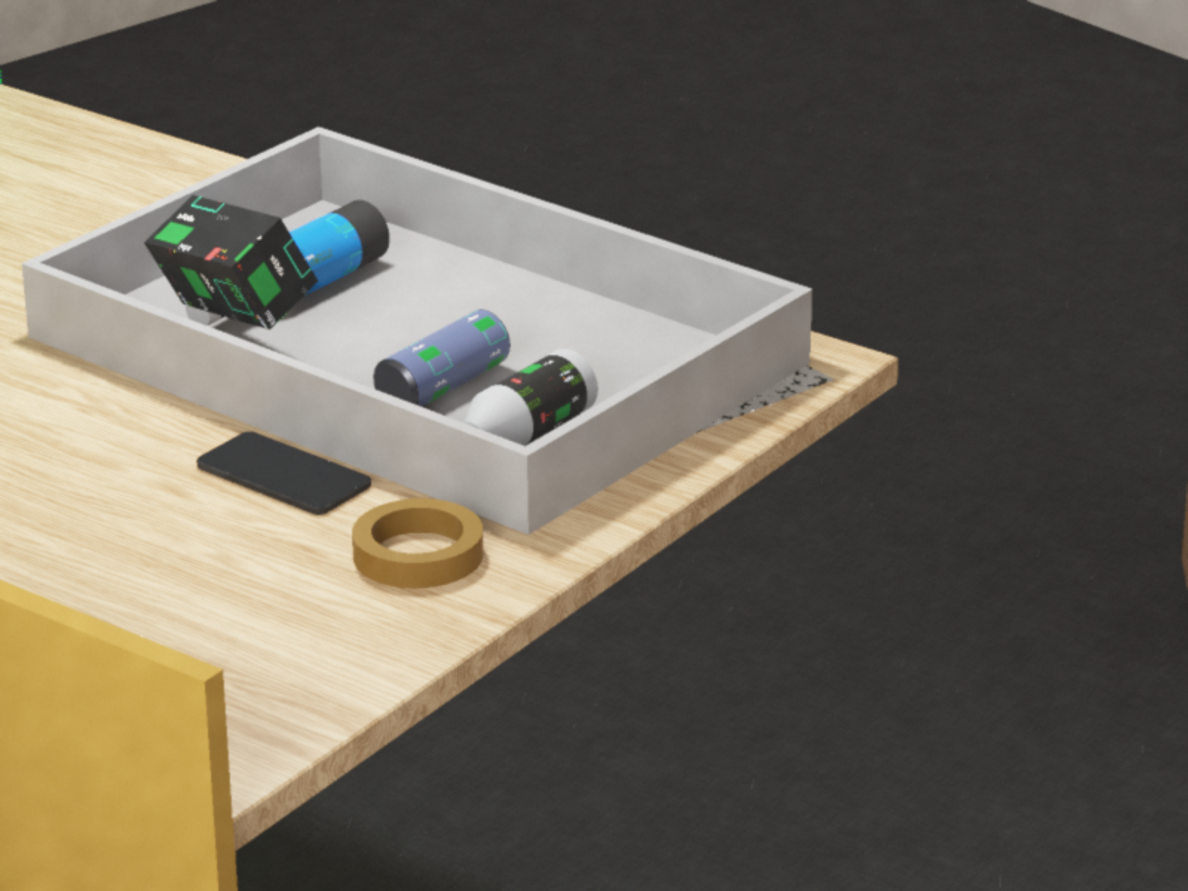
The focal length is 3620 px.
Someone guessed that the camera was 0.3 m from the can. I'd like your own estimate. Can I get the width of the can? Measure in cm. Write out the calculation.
Distance ≈ 320.1 cm
Opposite edges: (429, 336), (455, 386)
Apparent size = √((455 - 429)² + (386 - 336)²) = 56 px
Actual size = distance × apparent size / focal length = 320.1 × 56 / 3620 = 5.0 cm
